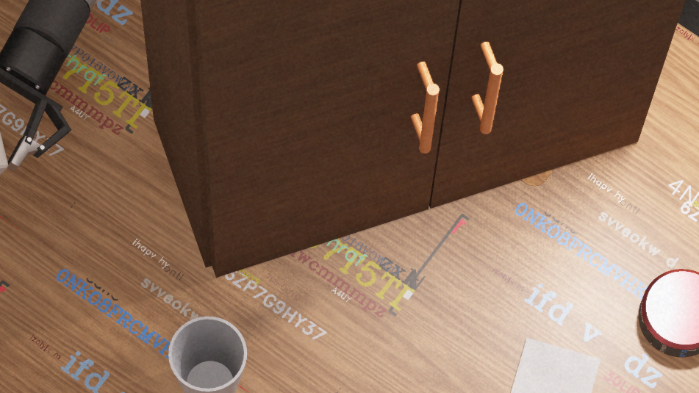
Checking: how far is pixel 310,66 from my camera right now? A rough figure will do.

243 cm

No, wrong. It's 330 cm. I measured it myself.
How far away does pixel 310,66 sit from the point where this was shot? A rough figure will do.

330 cm

